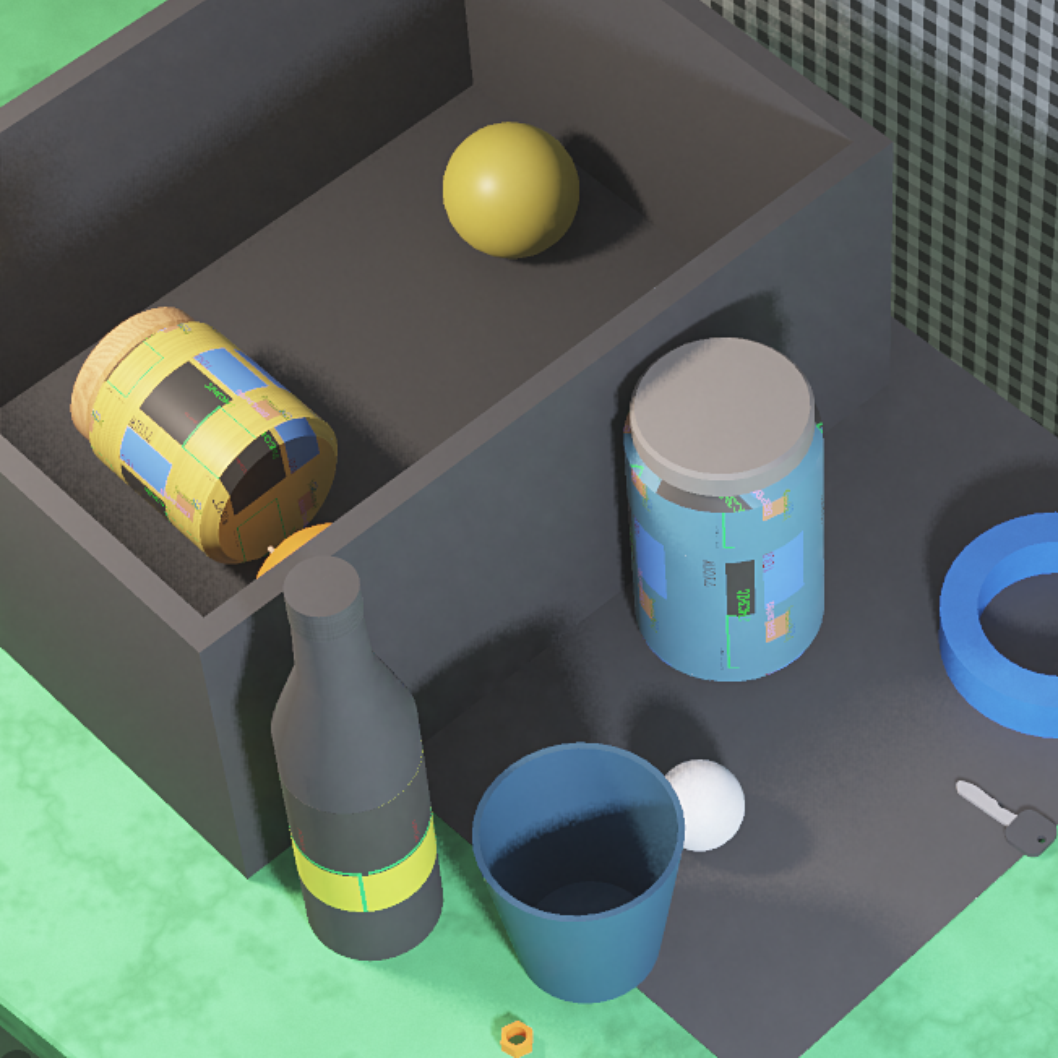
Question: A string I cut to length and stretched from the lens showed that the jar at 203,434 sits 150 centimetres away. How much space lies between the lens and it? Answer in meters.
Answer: 1.5 metres.

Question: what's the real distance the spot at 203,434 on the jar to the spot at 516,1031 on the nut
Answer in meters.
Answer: Straight line: 0.26 metres.

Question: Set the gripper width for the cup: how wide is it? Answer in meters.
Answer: 0.07 metres wide.

